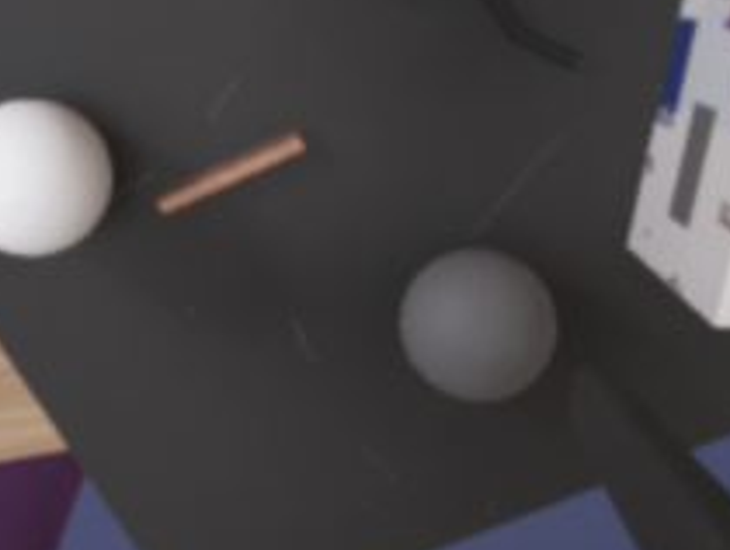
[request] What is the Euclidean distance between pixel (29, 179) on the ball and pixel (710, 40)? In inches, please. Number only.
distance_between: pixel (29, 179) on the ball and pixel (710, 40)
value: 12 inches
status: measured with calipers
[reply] 12
